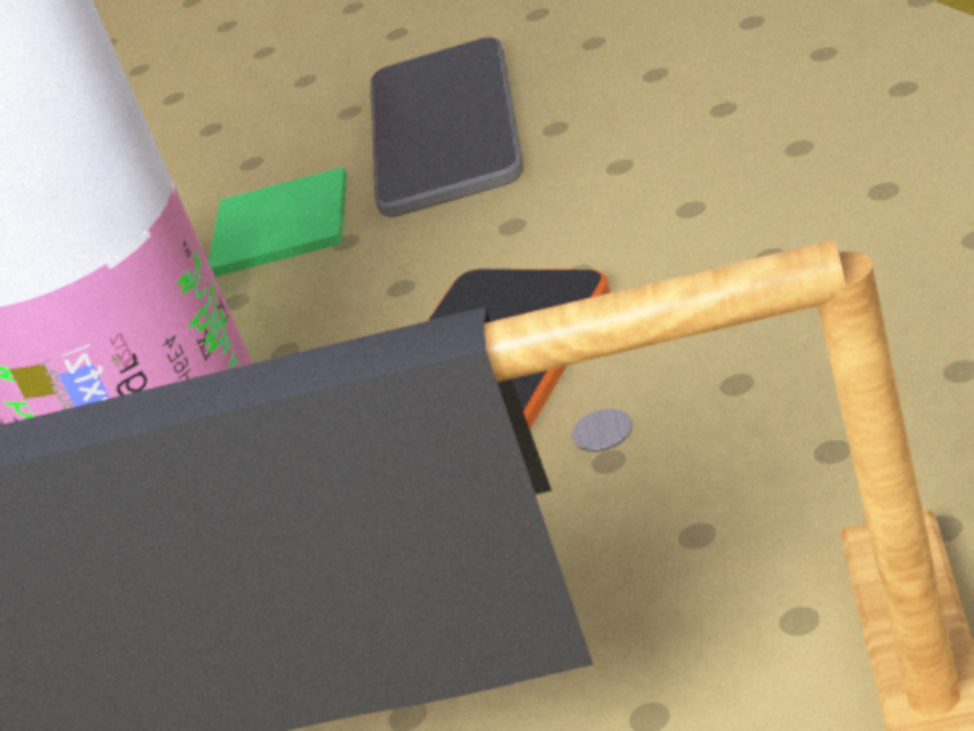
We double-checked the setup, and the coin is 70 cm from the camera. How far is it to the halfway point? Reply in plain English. It works out to 35 cm.
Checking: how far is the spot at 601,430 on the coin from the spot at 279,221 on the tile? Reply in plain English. The spot at 601,430 on the coin and the spot at 279,221 on the tile are 25 cm apart.
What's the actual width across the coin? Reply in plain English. The width across the coin works out to 2 cm.
